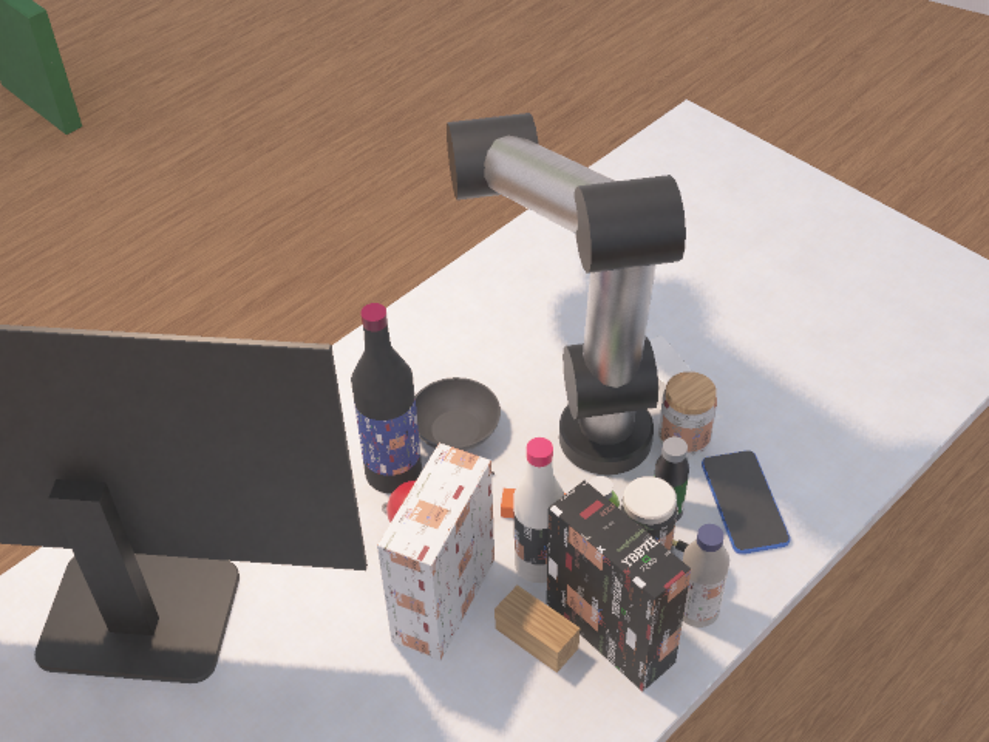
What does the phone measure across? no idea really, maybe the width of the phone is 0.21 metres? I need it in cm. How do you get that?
Depth ≈ 169.4 cm
Edge pixels: (718, 512), (770, 492)
Size in the image = √((770 - 718)² + (512 - 492)²) = 56 px
Focal length ≈ 1320 px
Real size = depth · size in the image / focal length = 169.4 · 56 / 1320 = 7.2 cm
